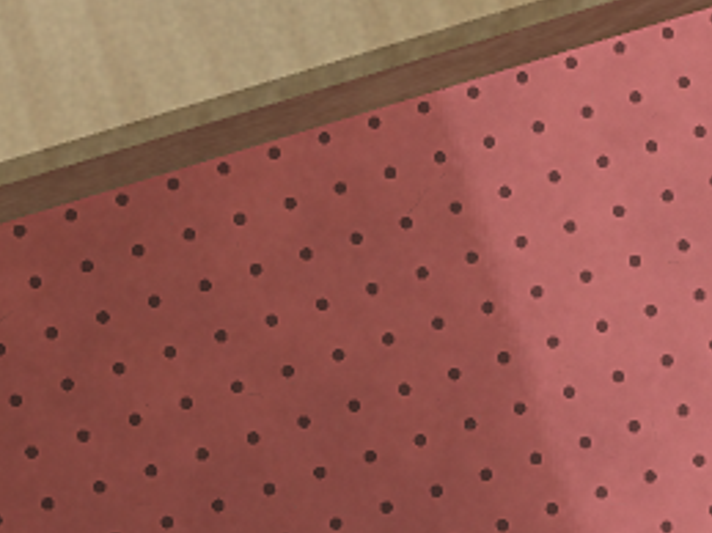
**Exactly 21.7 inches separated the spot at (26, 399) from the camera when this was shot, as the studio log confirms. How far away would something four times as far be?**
86.8 inches.

